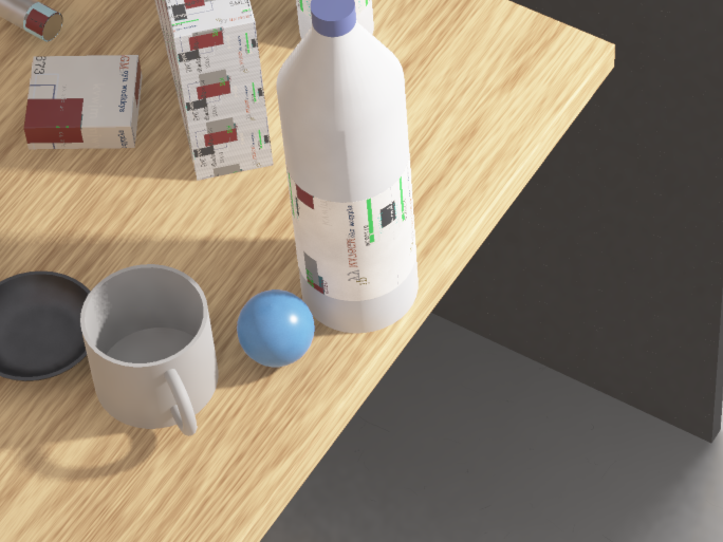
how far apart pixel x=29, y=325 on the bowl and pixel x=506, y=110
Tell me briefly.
It comes to 1.4 feet.
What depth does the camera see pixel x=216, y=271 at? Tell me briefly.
That's 7.1 feet.
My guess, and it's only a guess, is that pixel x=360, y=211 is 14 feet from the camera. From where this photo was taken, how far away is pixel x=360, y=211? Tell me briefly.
Close to 6.6 feet.
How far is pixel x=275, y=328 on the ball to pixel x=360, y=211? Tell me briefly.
Estimated: 0.4 feet.
